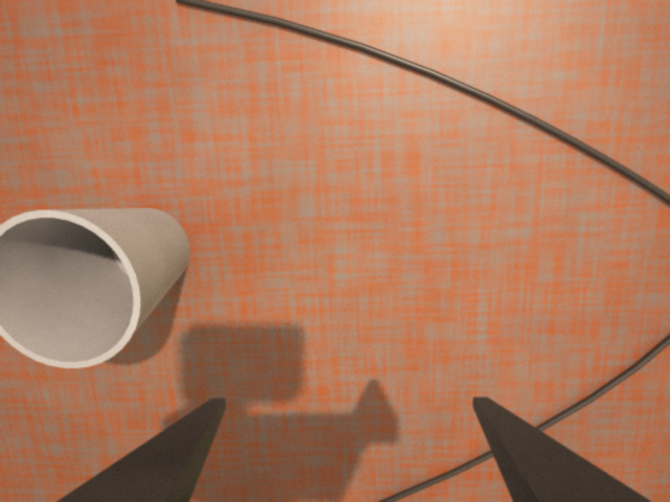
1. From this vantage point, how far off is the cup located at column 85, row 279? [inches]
9.5
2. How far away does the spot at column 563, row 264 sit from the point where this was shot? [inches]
10.3
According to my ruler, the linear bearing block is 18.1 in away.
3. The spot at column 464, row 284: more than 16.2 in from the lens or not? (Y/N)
N
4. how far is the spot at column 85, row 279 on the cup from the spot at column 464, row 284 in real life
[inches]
8.7
